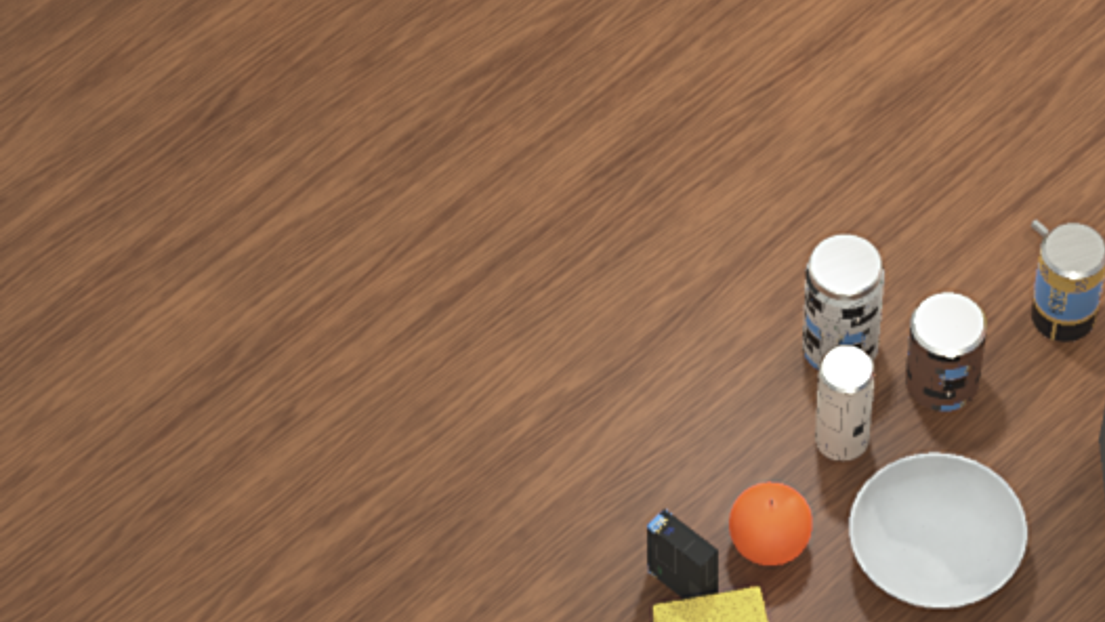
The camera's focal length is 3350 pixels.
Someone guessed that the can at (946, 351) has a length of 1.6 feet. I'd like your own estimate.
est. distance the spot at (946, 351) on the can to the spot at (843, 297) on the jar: 0.4 feet.
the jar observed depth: 10.5 feet.
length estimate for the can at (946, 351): 0.4 feet.
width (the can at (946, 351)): 0.2 feet.
